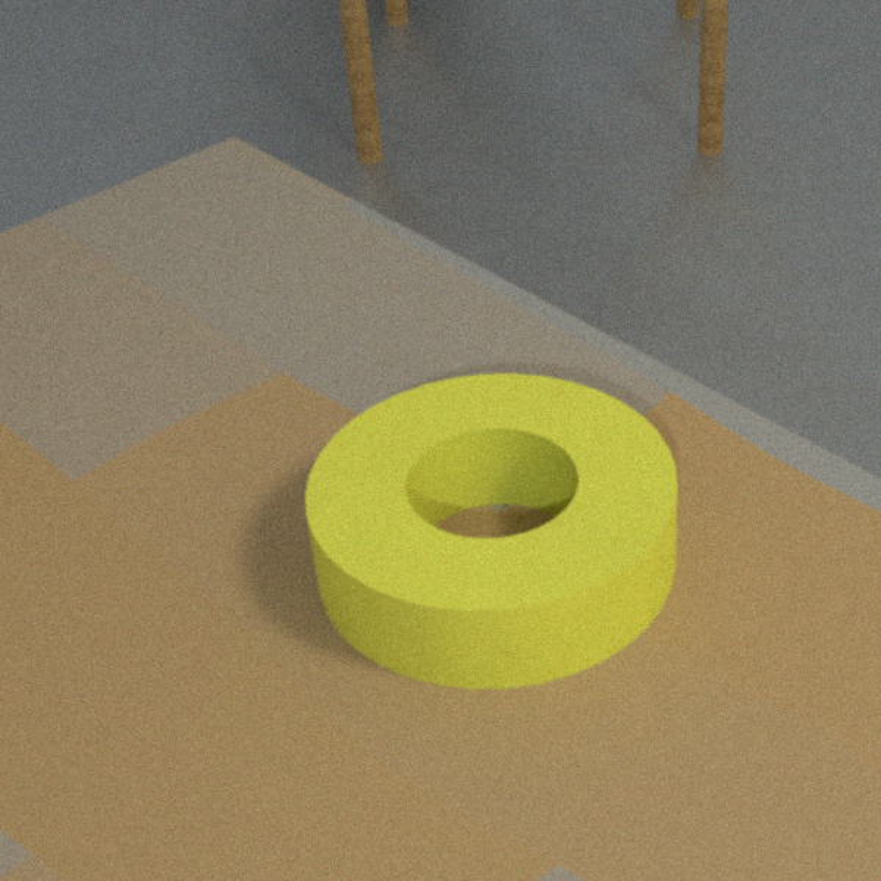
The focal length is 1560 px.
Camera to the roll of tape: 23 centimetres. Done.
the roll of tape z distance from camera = 23 centimetres
